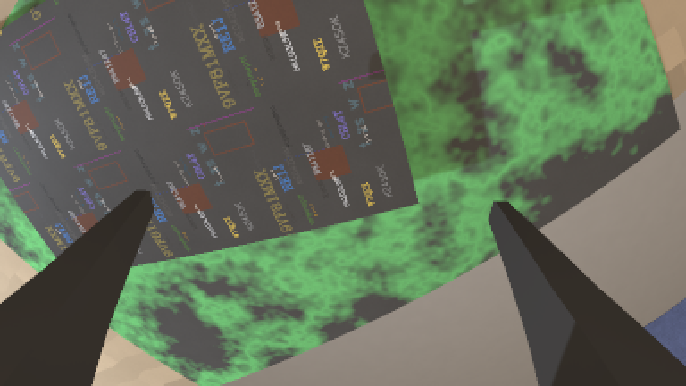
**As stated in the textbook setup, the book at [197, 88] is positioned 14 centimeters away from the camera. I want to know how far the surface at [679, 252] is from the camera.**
The depth is 144.5 centimeters.

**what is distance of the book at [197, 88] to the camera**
No need to estimate: it's 14 centimeters.

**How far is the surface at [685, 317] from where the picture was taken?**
Depth: 158.5 centimeters.

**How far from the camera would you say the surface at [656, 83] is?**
Depth: 16 centimeters.

